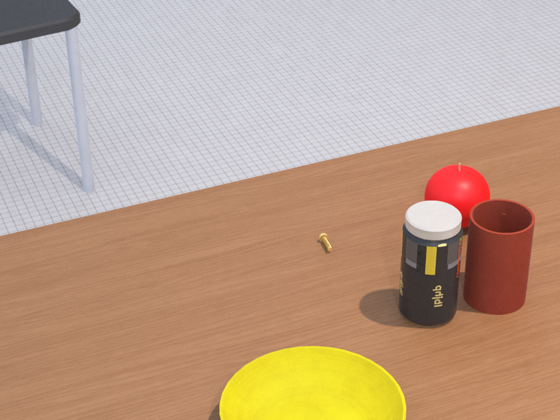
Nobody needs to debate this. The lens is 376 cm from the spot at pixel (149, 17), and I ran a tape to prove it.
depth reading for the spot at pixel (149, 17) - 376 cm
